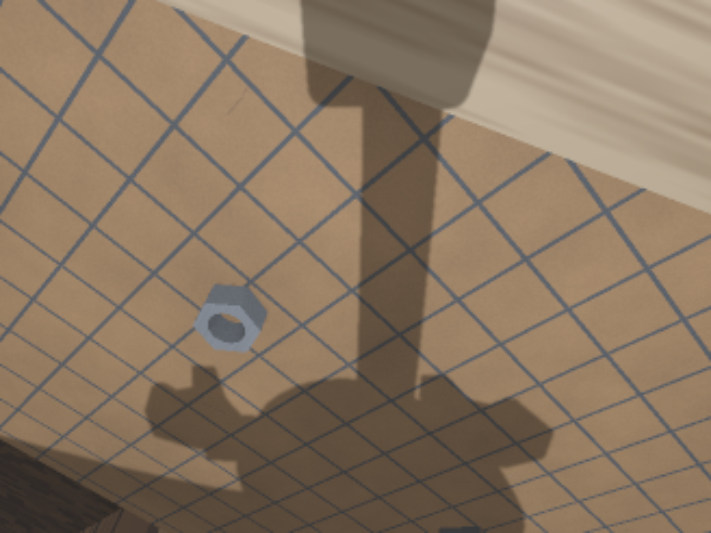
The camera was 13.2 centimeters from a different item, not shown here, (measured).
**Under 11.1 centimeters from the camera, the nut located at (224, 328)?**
no

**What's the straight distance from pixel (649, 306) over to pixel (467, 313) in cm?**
about 5 centimeters

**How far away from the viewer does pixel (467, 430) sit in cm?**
about 19.8 centimeters

